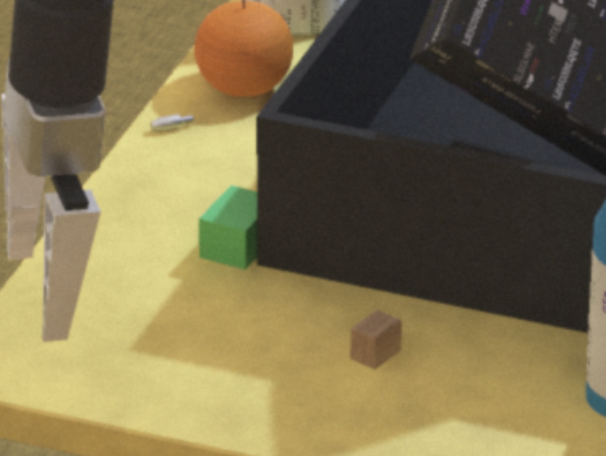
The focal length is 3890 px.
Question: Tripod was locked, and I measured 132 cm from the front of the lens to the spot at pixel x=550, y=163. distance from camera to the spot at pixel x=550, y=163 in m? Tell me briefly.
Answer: The stated value is 1.32 m.

